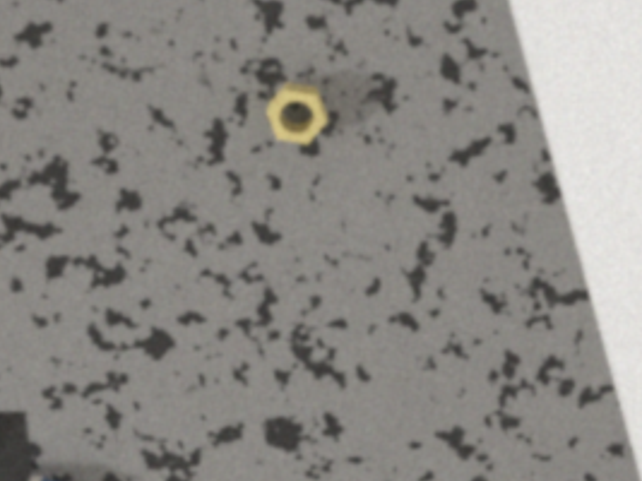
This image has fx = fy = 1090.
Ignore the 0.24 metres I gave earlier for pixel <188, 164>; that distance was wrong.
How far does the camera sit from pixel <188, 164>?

About 0.21 metres

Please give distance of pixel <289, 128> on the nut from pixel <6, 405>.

About 0.09 metres

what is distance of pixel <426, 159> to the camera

About 0.21 metres

